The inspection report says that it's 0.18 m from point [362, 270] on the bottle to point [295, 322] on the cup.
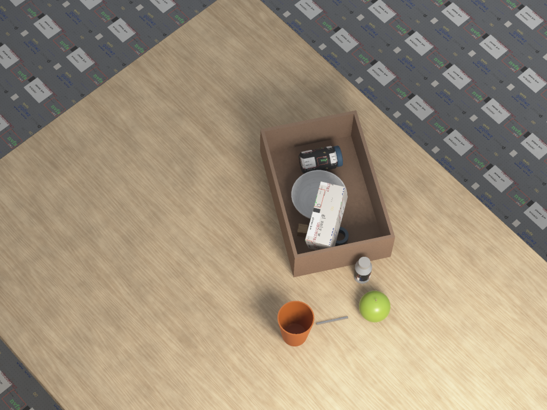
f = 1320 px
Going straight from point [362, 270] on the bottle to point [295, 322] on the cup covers 0.18 m.
